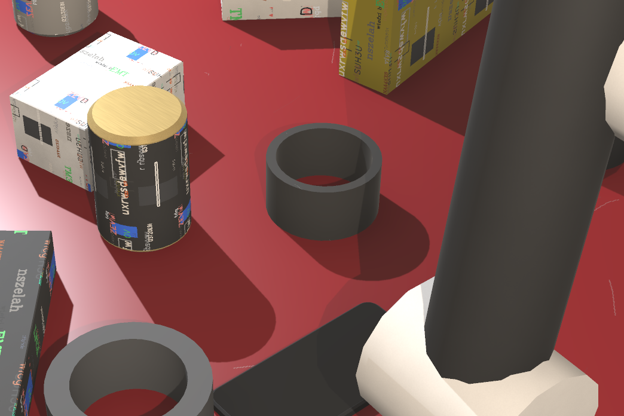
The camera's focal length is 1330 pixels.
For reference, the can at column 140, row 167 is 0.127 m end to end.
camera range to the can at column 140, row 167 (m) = 0.973
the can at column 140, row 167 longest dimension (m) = 0.127
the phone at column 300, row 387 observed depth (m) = 0.908
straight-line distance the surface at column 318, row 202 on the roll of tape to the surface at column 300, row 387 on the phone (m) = 0.167
